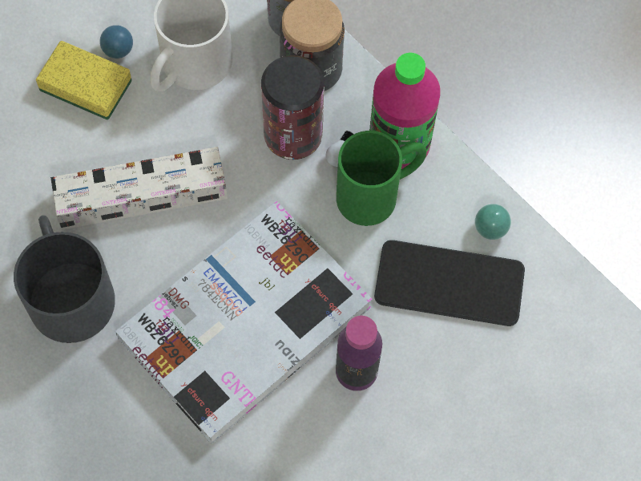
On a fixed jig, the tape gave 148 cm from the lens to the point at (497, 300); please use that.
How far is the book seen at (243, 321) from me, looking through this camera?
About 145 cm.

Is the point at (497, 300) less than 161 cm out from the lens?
Yes.

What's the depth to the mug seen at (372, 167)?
About 153 cm.

